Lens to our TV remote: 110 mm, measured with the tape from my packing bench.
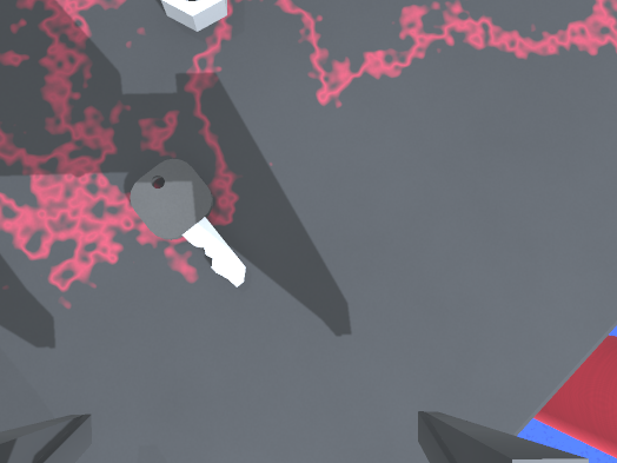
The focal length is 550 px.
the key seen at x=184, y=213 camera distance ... 164 mm
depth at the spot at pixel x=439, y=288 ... 169 mm
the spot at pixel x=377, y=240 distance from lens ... 170 mm
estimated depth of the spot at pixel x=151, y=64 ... 172 mm
